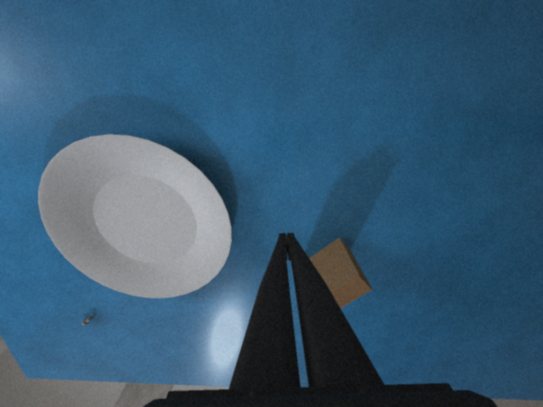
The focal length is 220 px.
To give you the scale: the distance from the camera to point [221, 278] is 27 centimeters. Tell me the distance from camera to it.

27 centimeters

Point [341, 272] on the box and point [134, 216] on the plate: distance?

21.6 centimeters

